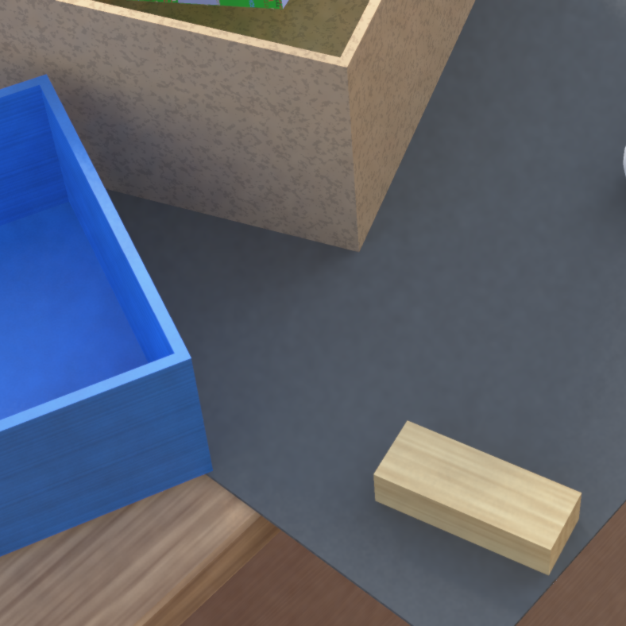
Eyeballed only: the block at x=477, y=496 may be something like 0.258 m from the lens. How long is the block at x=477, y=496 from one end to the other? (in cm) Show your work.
Distance from the camera ≈ 74.6 cm
Edge pixels: (385, 456), (569, 536)
Span in the image = √((569 - 385)² + (536 - 456)²) = 201 px
Focal length ≈ 1810 px
Real span = distance from the camera · span in the image / focal length = 74.6 · 201 / 1810 = 8.3 cm
